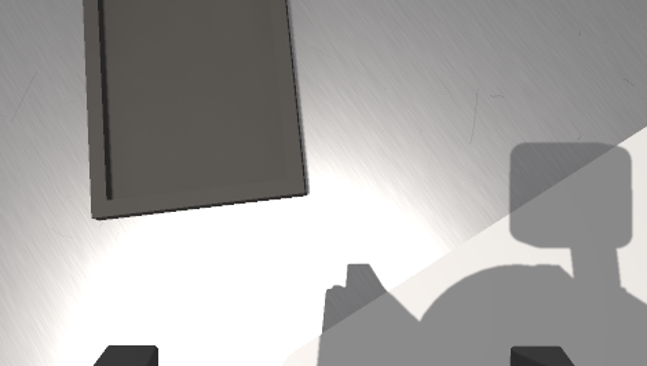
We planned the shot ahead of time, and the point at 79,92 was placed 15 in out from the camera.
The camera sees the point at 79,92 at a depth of 15 in.
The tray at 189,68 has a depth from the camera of 15 in.
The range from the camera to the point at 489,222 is 14 in.
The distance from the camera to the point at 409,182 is 14 in.
